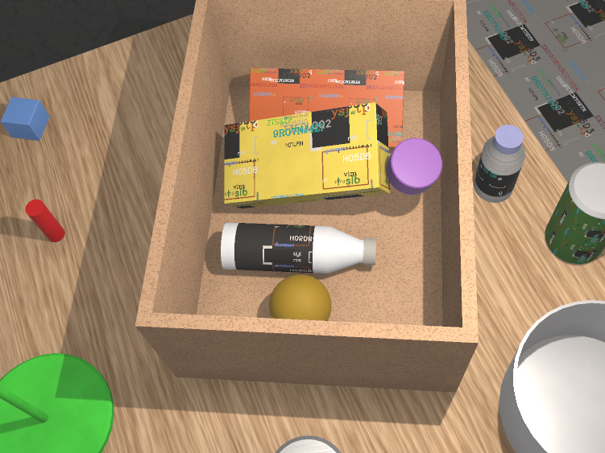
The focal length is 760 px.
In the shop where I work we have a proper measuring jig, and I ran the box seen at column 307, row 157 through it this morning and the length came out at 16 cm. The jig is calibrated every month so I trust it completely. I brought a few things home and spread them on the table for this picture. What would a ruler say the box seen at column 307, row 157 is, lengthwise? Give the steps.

Physical size = 16.0 cm, as given
No estimate is needed, so the answer is 16.0 cm.
